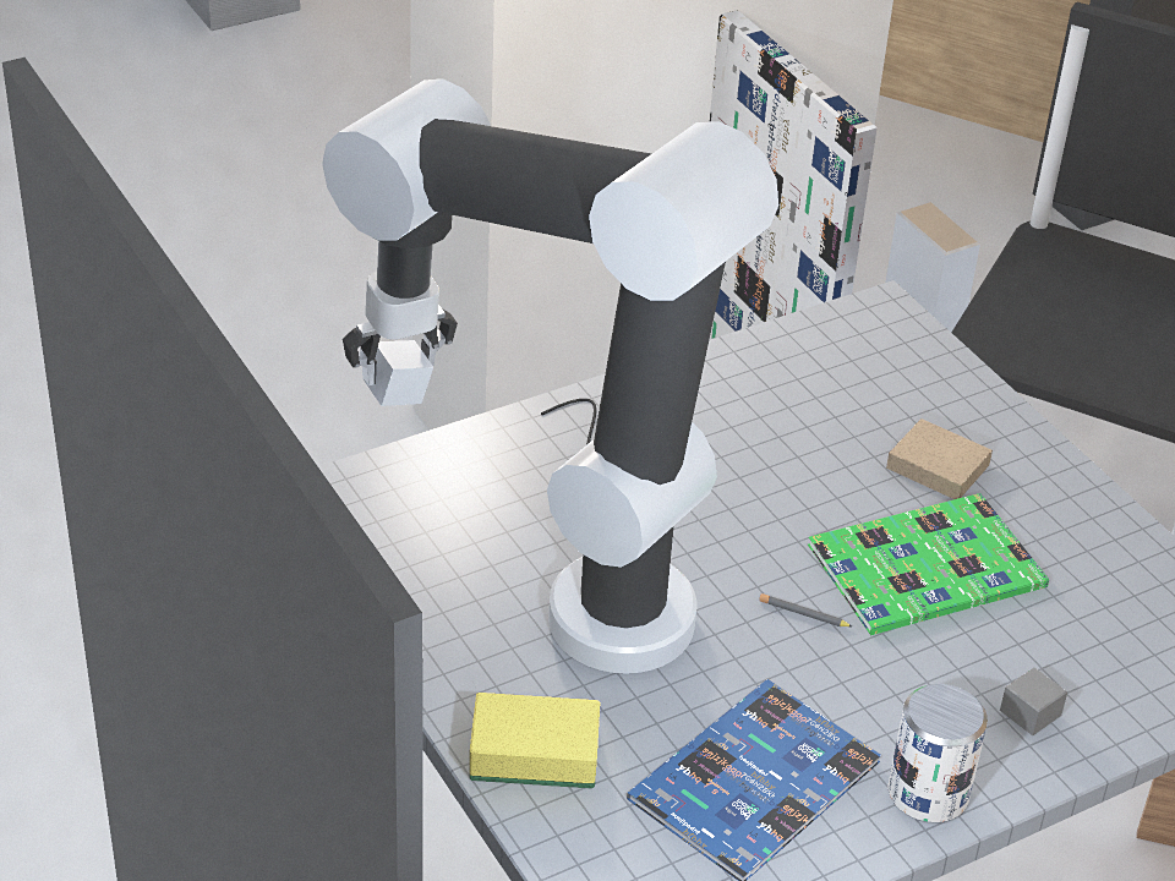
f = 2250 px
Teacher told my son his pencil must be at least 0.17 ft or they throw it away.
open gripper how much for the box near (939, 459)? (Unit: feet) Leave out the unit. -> 0.3
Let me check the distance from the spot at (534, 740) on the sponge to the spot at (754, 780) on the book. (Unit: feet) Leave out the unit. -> 0.7
